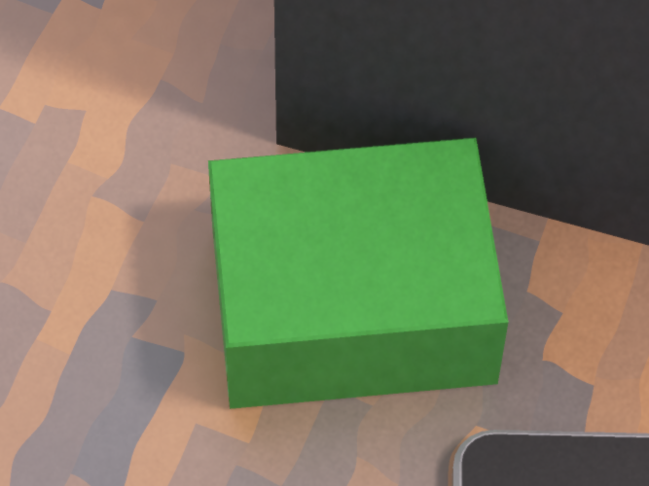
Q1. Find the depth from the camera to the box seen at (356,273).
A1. About 54.3 centimetres from the camera.

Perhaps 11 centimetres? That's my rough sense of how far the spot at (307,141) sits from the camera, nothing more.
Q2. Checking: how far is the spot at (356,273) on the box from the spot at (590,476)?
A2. Around 7.8 centimetres.

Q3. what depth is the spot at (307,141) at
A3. The spot at (307,141) sits about 59.9 centimetres away.

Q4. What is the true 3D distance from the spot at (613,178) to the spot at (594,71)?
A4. I get 4.5 centimetres.

